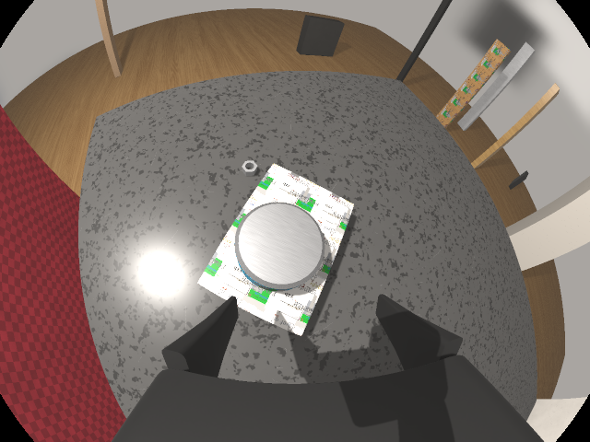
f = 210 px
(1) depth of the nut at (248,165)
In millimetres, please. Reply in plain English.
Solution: Along the camera's viewing axis, the nut at (248,165) is 291 millimetres out.
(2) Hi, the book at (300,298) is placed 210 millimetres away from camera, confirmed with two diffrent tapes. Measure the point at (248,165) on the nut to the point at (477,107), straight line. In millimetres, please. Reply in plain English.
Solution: A straight line from the point at (248,165) on the nut to the point at (477,107) would be 2910 millimetres long.
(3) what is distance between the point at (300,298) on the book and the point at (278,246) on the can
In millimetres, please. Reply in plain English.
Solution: The 3D distance between the point at (300,298) on the book and the point at (278,246) on the can comes to 64 millimetres.
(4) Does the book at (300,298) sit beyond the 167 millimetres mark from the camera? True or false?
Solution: true
